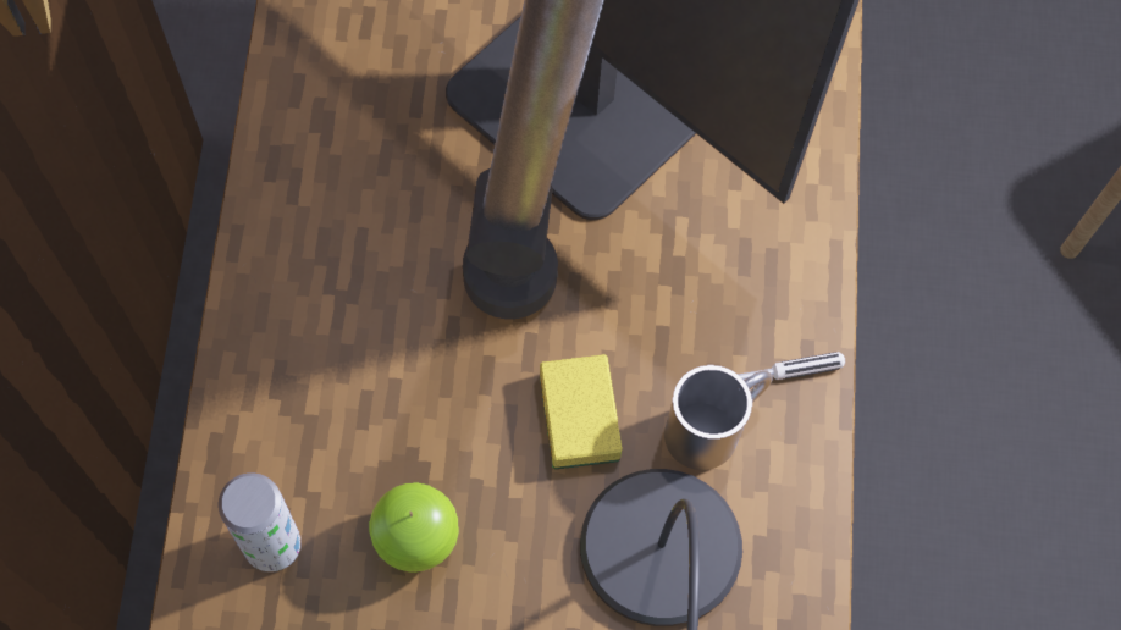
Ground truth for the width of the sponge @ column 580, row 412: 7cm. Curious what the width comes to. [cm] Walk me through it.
Real size ≈ 7.0 cm (from the question)
There's nothing to calculate: the width is 7.0 cm.
